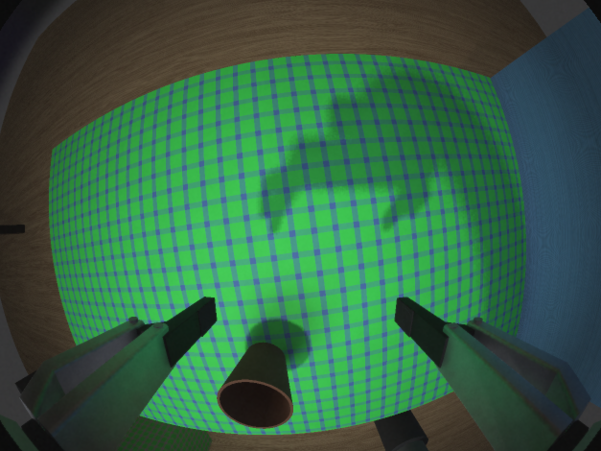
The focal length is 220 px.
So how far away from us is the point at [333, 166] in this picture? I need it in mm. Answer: 259mm
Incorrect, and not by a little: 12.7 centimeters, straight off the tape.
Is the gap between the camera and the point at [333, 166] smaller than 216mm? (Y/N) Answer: Y
